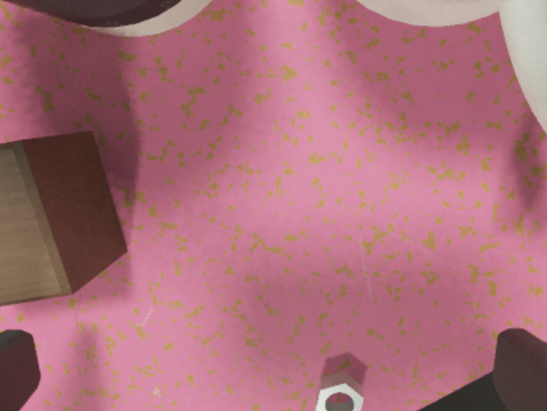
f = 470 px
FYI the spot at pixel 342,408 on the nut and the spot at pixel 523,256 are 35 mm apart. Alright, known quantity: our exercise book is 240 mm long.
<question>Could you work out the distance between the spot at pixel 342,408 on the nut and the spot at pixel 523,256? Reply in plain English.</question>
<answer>35 mm</answer>
